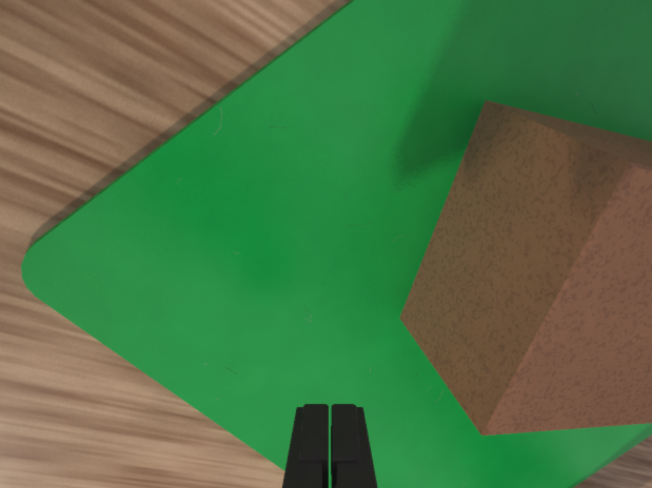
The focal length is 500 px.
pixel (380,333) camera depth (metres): 0.221
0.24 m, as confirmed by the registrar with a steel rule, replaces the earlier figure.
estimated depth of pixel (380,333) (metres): 0.24
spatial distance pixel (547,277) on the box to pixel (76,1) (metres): 0.163
